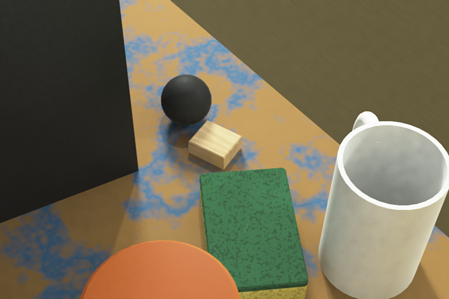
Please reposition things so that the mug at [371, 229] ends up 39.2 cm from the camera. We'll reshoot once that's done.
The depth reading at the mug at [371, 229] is 44.5 cm.
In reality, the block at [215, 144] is 3.5 cm wide.
